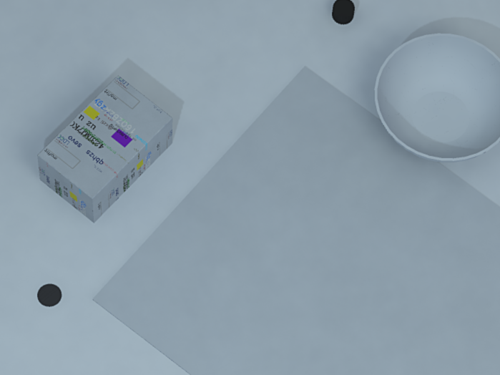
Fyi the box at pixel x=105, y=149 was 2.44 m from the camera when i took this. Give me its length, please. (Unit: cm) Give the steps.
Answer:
Distance ≈ 244.0 cm (as stated)
Opposite edges: (59, 195), (151, 101)
Size in the image = √((151 − 59)² + (195 − 101)²) = 132 px
Focal length ≈ 2290 px
Physical size = distance × size in the image / focal length = 244.0 × 132 / 2290 = 14.1 cm
